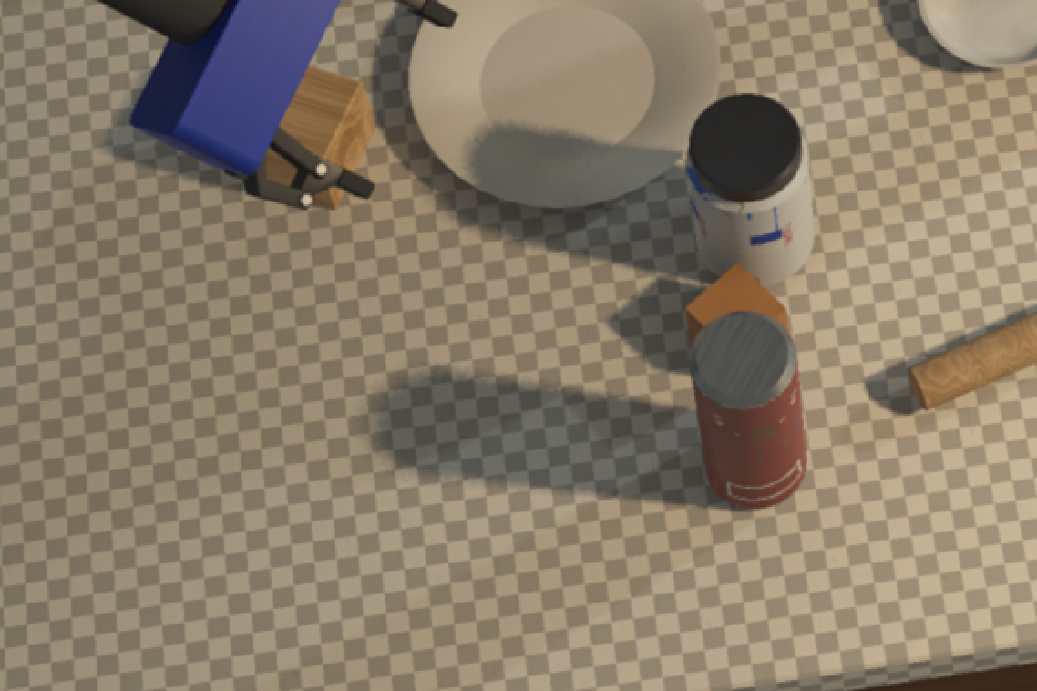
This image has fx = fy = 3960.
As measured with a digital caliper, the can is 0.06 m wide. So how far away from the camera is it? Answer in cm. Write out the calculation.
Real size = 6.0 cm, as given
Edges: (698, 417), (801, 402)
Size in the image = √((801 − 698)² + (417 − 402)²) = 104 px
Distance = focal length × real size / size in the image = 3960 × 6.0 / 104 = 228.5 cm
